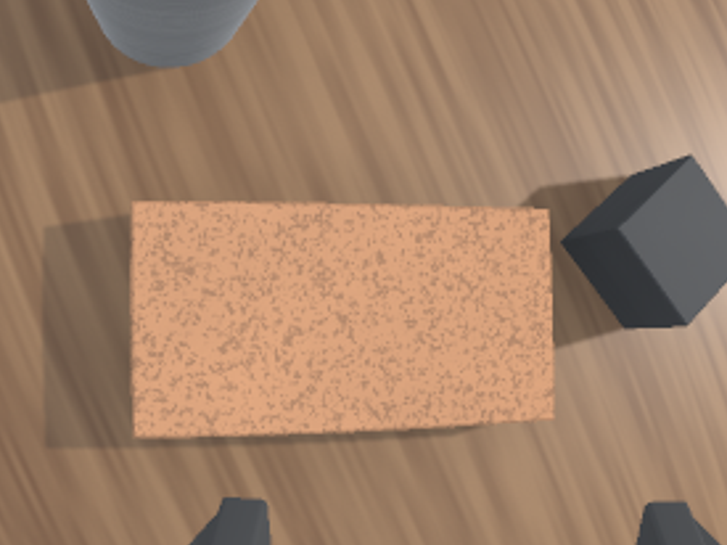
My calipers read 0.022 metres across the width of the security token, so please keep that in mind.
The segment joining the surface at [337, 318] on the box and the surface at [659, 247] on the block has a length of 0.098 metres.
